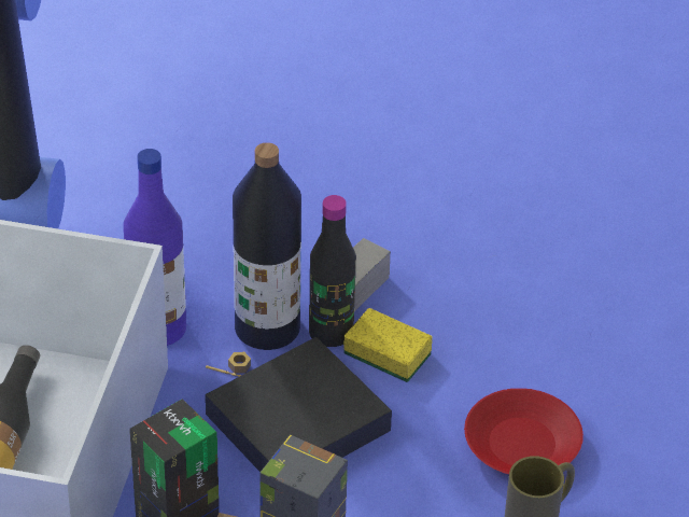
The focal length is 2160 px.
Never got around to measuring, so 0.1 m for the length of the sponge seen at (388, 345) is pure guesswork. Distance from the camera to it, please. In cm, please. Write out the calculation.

Physical size ≈ 10.7 cm
Edges: (350, 327), (424, 361)
Size in the image = √((424 - 350)² + (361 - 327)²) = 81 px
Depth = focal length · physical size / size in the image = 2160 · 10.7 / 81 = 285.3 cm
